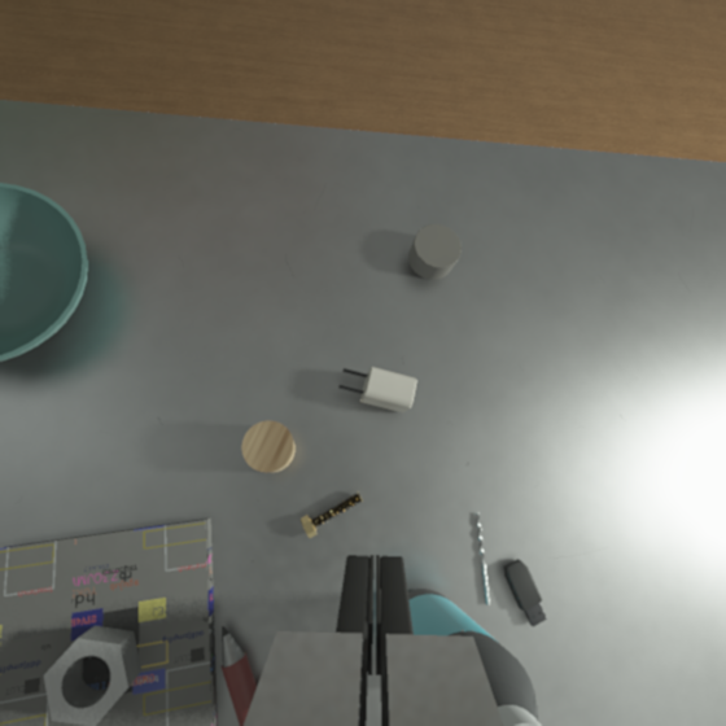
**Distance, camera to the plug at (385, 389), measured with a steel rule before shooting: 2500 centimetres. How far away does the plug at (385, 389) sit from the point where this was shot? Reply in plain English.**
2500 centimetres can't be right. It looks like about 29.5 centimetres.

